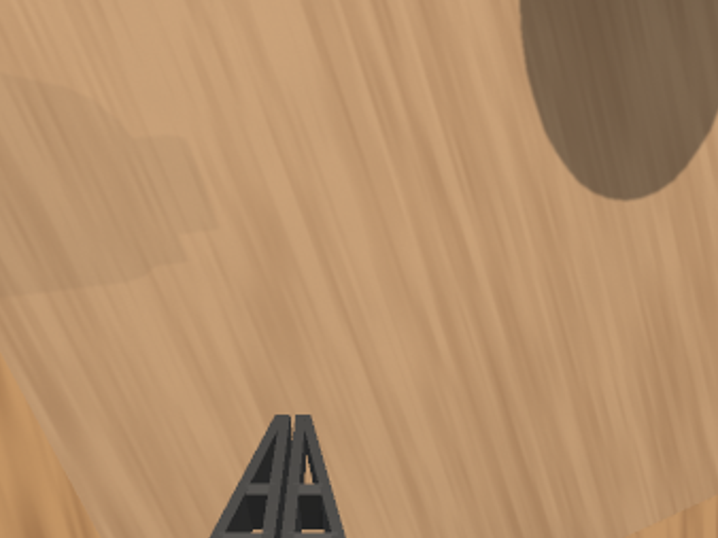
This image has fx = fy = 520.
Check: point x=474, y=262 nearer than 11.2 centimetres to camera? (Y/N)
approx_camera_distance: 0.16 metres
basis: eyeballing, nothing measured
N
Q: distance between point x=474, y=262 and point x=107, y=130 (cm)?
10.2 centimetres
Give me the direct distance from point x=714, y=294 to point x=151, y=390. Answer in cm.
17 centimetres
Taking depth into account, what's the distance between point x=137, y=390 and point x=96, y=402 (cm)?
1.1 centimetres
